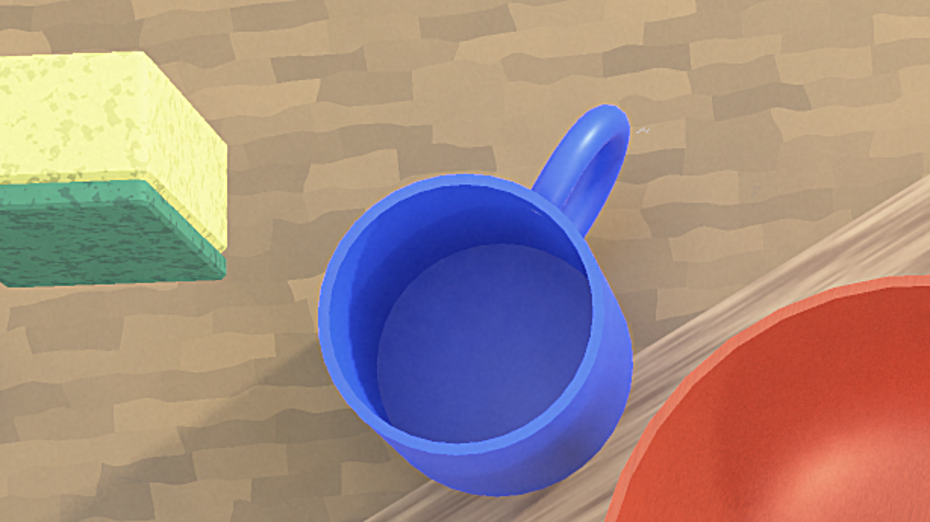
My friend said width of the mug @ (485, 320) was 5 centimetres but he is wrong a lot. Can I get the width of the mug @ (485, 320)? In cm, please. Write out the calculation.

Distance from the camera ≈ 91.7 cm
Edges: (319, 303), (615, 299)
Size in pixels = √((615 - 319)² + (303 - 299)²) = 296 px
Focal length ≈ 3430 px
True size = distance from the camera × size in pixels / focal length = 91.7 × 296 / 3430 = 7.9 cm
